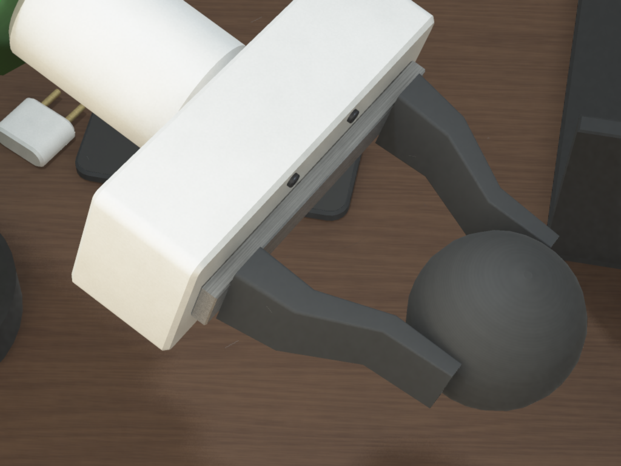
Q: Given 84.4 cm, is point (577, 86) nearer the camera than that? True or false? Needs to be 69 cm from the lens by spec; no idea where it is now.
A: false
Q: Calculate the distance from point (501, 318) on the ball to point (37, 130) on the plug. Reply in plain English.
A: From point (501, 318) on the ball to point (37, 130) on the plug it is 53 cm.
